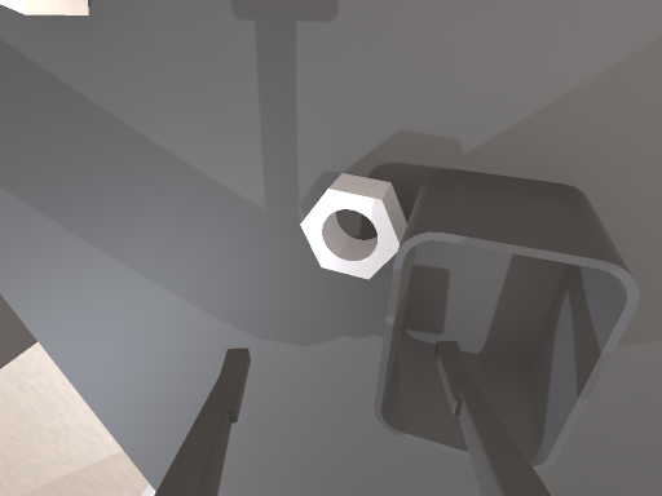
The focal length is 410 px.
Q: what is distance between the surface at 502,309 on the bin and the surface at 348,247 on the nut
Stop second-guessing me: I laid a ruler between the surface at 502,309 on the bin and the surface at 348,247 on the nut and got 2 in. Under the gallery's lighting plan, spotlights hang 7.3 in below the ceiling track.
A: The segment joining the surface at 502,309 on the bin and the surface at 348,247 on the nut has a length of 2 in.
